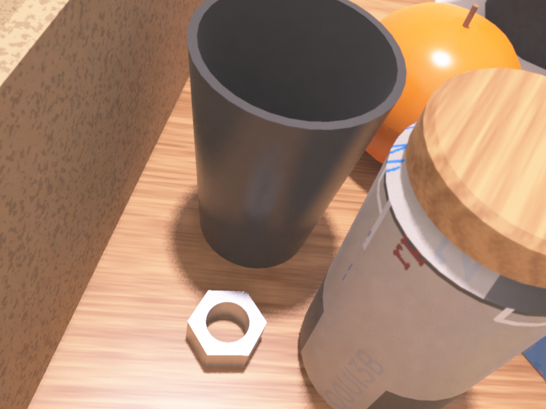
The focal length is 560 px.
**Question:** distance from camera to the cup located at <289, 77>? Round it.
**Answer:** 22 cm

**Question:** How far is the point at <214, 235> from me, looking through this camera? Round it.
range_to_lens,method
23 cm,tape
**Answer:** 23 cm

